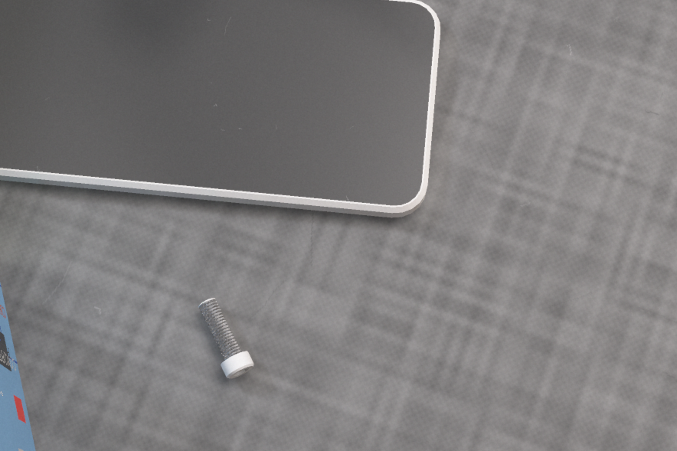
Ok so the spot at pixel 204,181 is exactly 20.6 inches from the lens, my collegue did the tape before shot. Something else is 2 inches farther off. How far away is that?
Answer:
22.6 inches
